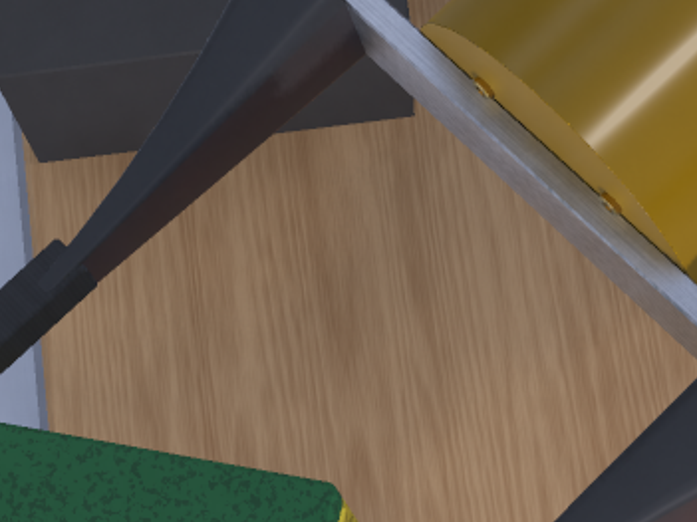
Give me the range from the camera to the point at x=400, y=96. 88.1 centimeters.
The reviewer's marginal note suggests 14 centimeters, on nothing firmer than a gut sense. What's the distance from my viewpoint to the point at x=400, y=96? 88.1 centimeters.
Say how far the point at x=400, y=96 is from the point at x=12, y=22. 12.8 centimeters.
